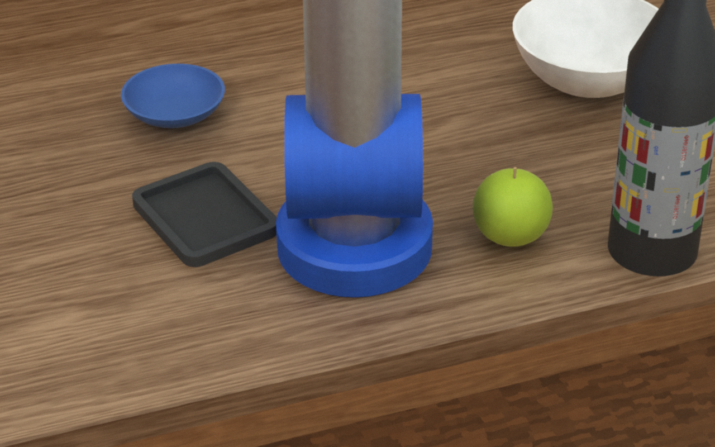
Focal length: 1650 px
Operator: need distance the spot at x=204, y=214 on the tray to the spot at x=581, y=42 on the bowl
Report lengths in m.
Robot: about 0.45 m
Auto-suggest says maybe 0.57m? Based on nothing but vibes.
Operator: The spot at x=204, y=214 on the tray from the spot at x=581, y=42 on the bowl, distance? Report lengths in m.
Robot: about 0.45 m
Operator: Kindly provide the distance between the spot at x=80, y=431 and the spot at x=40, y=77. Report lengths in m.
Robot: about 0.49 m
